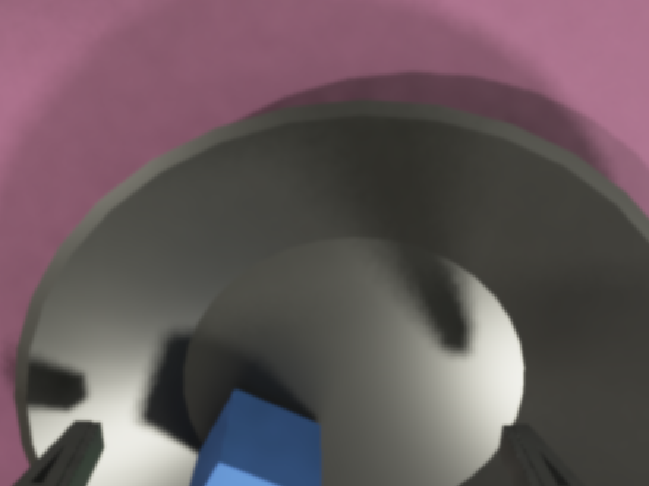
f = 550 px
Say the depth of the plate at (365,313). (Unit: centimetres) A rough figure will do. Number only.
15

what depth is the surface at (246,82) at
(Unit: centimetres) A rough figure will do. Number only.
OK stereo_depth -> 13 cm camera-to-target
13

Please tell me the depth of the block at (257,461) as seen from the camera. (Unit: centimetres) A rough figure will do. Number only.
14

